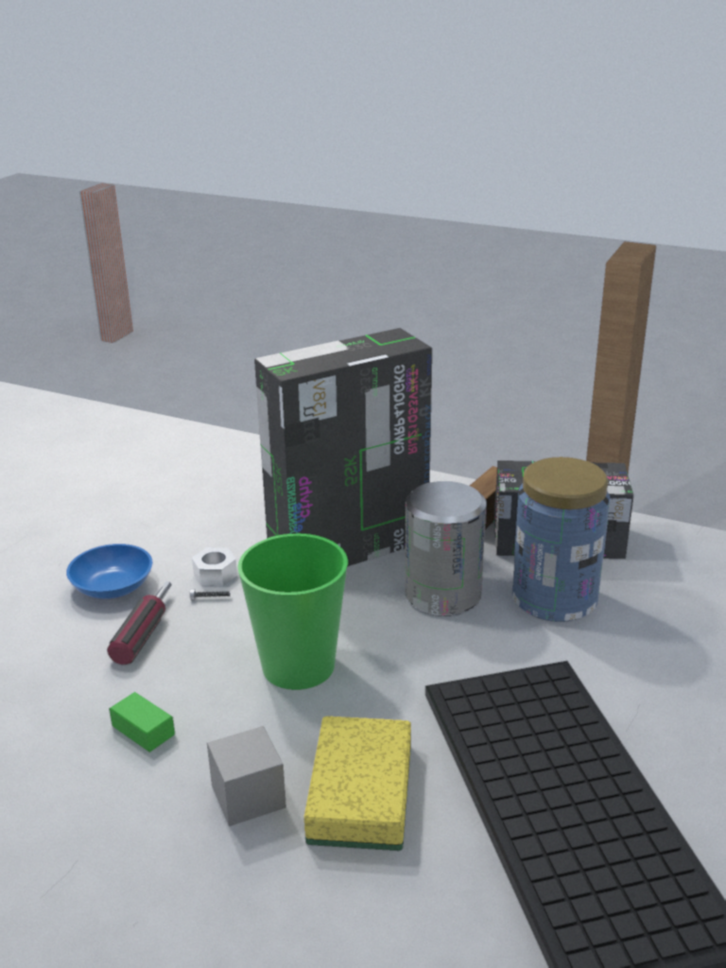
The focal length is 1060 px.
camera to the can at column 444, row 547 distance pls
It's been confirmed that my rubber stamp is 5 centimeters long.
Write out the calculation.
Actual size ≈ 12.6 cm
Endpoints: (444, 615), (446, 481)
Apparent size = sqrt((446 - 444)^2 + (615 - 481)^2) = 134 px
Depth = focal length * actual size / apparent size = 1060 * 12.6 / 134 = 99.7 cm
